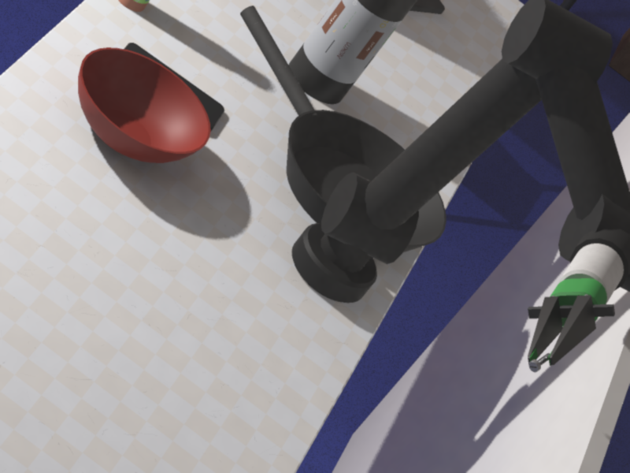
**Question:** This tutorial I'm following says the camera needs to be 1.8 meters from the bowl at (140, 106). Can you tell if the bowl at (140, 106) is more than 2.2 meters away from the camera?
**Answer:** yes

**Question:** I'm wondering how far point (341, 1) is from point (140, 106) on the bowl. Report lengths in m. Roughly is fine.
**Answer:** 0.4 meters

